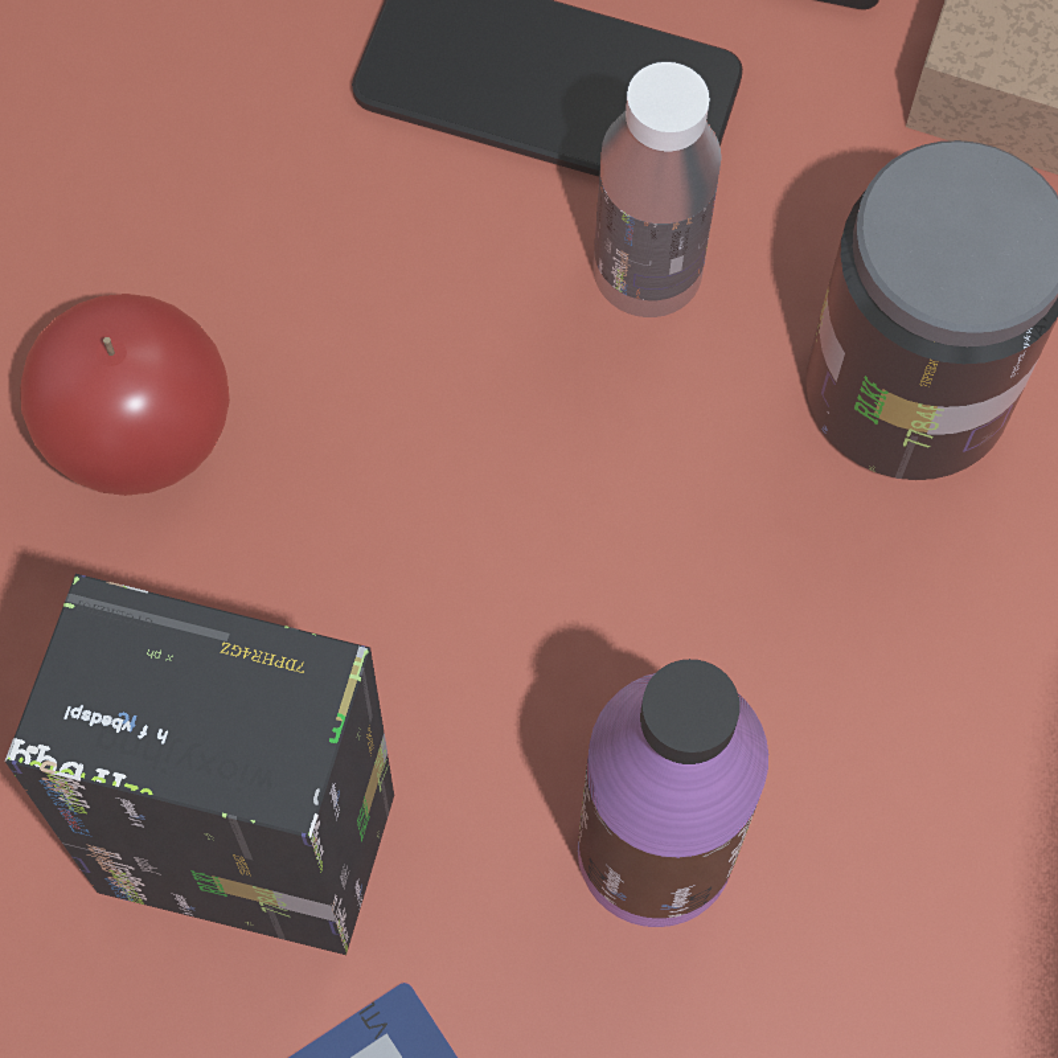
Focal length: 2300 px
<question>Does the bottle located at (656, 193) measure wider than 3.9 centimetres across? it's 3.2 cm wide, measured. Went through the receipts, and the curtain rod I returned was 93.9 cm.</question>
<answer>No.</answer>
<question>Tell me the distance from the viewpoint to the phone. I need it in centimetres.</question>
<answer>71.7 centimetres.</answer>
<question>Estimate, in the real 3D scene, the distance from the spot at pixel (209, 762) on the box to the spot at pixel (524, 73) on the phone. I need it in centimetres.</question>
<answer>29.2 centimetres.</answer>
